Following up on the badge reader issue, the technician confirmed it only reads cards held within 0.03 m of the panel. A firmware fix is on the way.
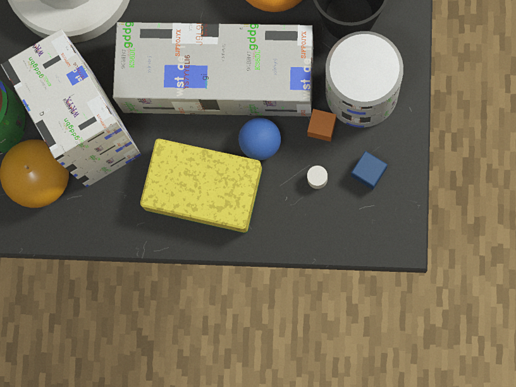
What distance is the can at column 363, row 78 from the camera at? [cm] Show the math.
Actual span ≈ 7.2 cm
Edge pixels: (325, 79), (401, 79)
Span in the image = 401 - 325 = 76 px
Focal length ≈ 1390 px
Depth = focal length × actual span / span in the image = 1390 × 7.2 / 76 = 131.7 cm
